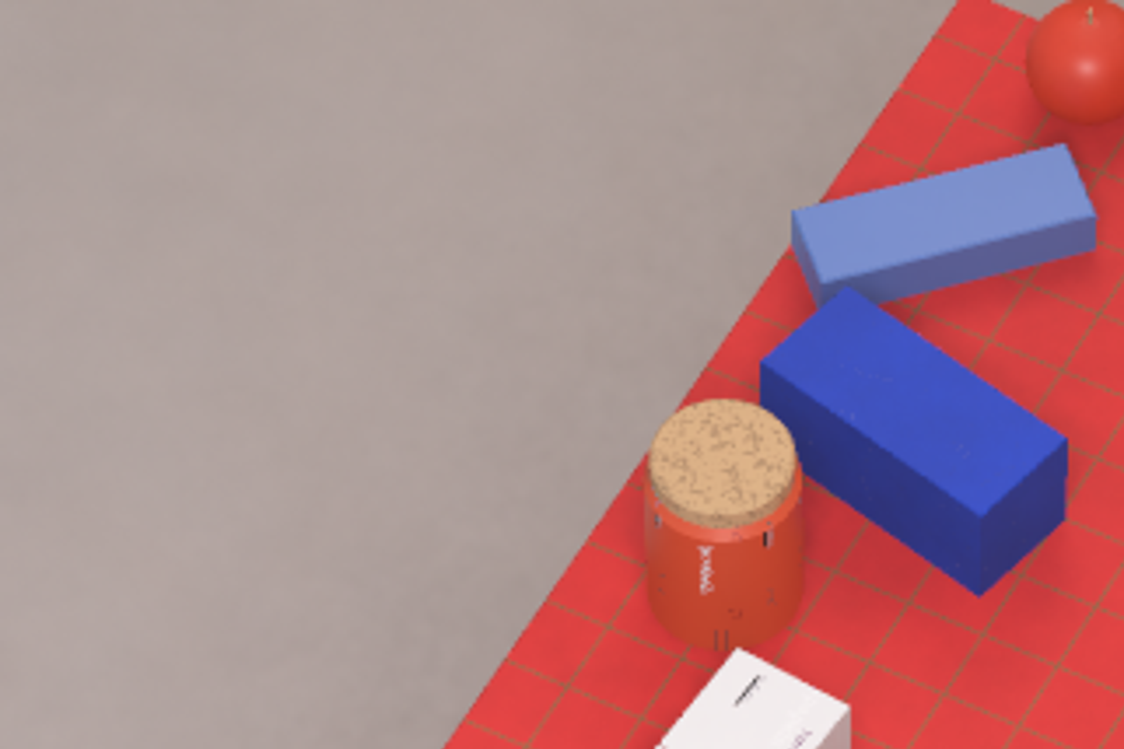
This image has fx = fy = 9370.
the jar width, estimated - 0.08 meters
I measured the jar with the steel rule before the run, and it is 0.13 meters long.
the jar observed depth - 4.64 meters
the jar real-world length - 0.13 meters
